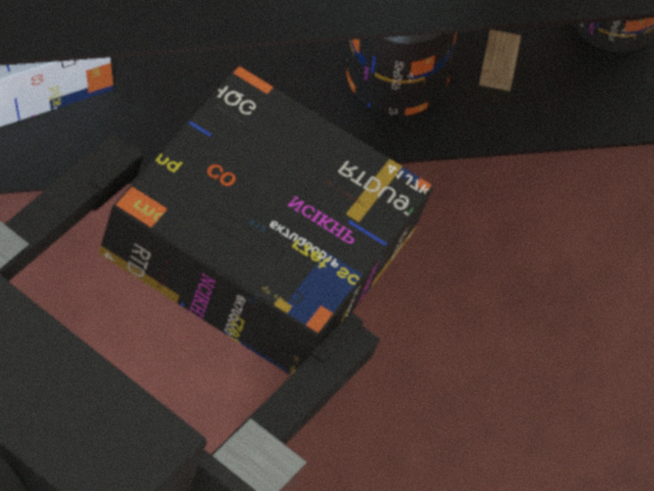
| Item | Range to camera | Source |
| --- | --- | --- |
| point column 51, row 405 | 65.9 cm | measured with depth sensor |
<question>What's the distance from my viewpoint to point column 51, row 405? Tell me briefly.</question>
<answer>65.9 cm, going by the figure you gave.</answer>
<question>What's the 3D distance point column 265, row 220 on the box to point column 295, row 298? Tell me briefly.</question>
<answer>It comes to 2.7 cm.</answer>
